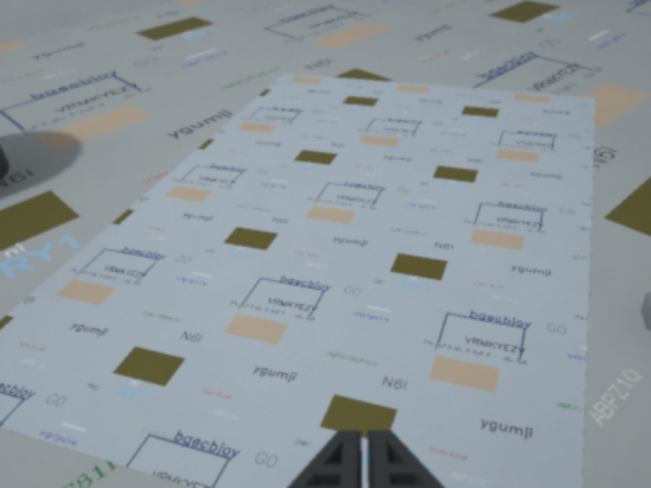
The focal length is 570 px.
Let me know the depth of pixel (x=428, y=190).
273 millimeters
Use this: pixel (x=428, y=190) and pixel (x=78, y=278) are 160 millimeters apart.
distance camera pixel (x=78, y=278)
243 millimeters
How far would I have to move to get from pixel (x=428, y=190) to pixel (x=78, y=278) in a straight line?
160 millimeters
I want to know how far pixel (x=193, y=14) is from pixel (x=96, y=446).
478 millimeters
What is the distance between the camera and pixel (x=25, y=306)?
231 millimeters
